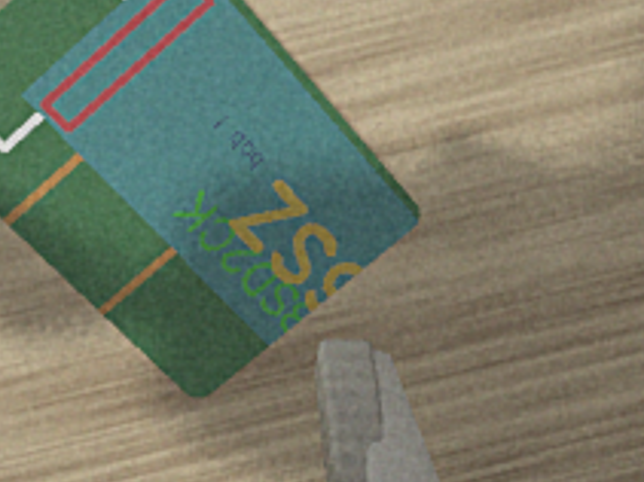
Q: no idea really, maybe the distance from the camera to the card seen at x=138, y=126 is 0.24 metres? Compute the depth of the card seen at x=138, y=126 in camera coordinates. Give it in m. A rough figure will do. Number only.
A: 0.18
